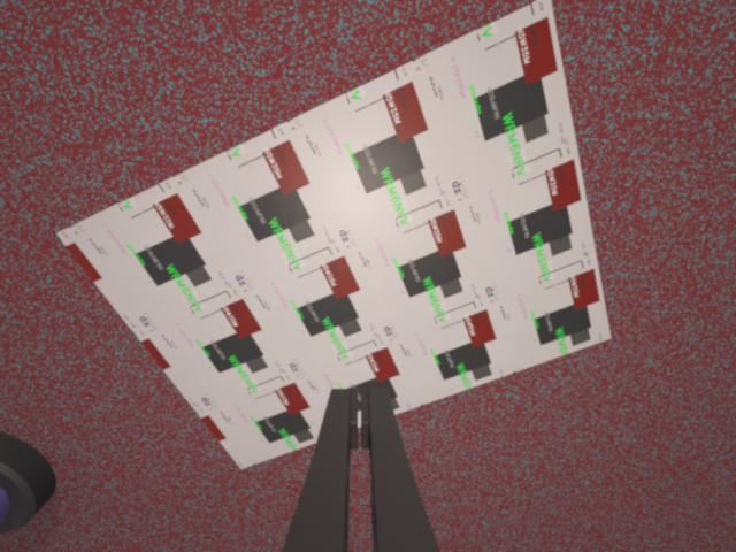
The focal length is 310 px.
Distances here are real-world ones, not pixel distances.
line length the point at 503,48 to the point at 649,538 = 437mm.
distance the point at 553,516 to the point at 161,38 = 448mm.
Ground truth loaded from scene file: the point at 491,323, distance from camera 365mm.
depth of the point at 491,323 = 365mm.
